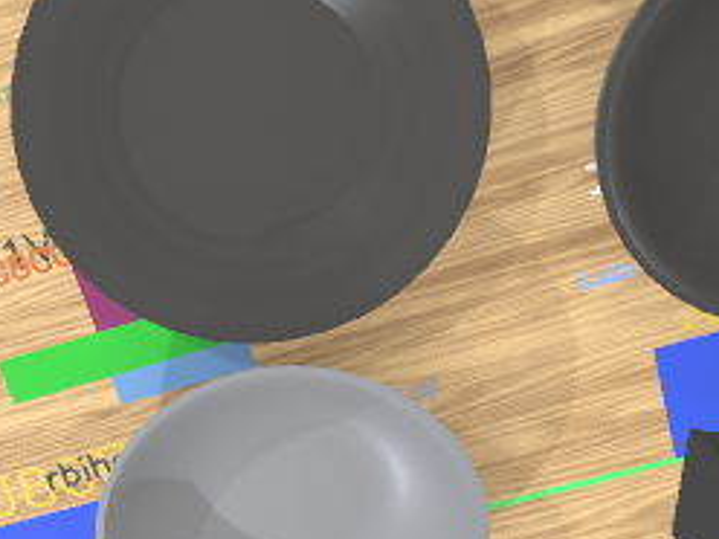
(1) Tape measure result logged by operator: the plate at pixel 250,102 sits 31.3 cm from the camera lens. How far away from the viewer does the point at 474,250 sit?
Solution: 34.1 cm
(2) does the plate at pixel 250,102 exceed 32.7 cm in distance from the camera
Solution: No
